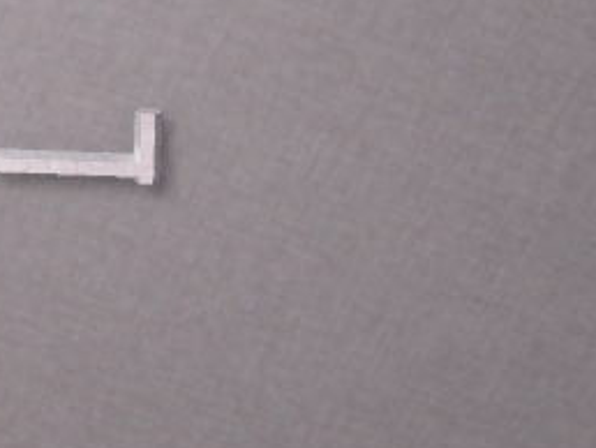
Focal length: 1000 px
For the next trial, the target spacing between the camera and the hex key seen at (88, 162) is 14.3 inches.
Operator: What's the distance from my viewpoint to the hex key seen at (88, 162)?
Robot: 10.5 inches.
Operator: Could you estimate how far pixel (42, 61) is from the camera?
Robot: 10.4 inches.
